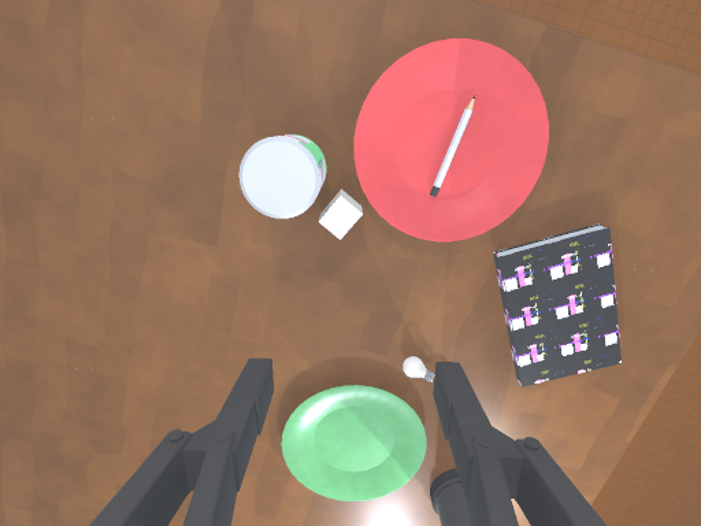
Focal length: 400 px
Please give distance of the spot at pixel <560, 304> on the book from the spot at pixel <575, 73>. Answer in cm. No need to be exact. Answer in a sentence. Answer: My estimate is 27 centimeters.
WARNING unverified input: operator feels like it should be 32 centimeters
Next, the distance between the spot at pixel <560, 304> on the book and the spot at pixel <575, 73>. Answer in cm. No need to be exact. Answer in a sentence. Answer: I'd say 27 centimeters.
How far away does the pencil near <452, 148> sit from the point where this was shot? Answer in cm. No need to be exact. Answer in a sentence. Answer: The depth is 45 centimeters.
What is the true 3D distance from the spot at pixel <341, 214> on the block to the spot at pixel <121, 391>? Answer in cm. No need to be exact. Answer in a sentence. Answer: My estimate is 41 centimeters.
